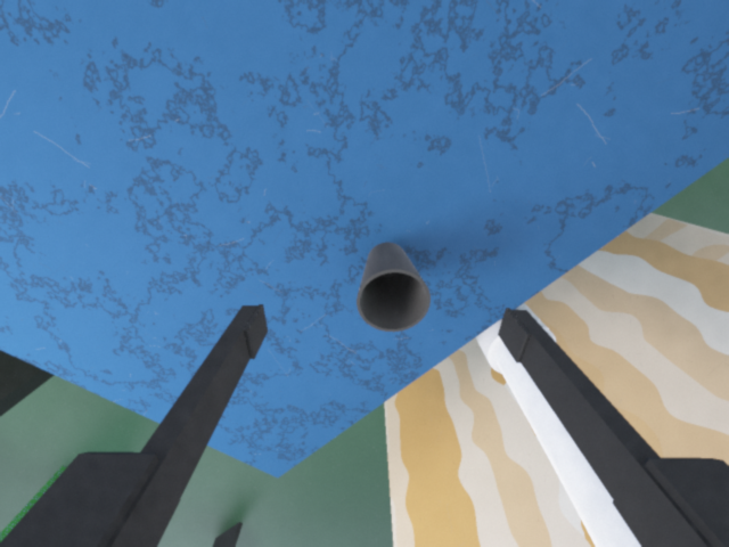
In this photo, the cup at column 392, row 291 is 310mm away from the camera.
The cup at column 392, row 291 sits 310mm from the camera.
